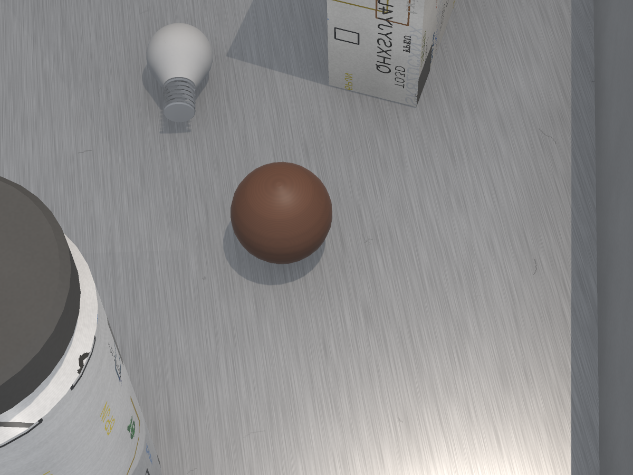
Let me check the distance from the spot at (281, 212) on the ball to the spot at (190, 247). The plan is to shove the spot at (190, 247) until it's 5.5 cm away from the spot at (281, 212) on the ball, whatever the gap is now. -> 4.7 cm
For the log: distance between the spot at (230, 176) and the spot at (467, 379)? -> 11.5 cm
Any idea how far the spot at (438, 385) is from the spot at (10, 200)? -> 17.5 cm
